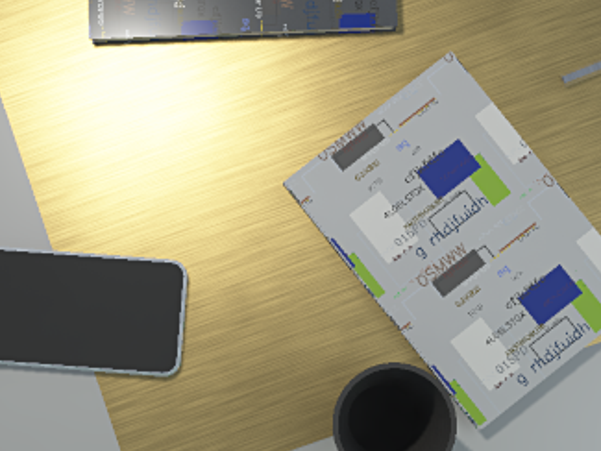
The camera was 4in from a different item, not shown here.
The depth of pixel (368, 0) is 36in.
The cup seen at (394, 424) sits 35in from the camera.
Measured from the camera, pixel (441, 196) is 35in away.
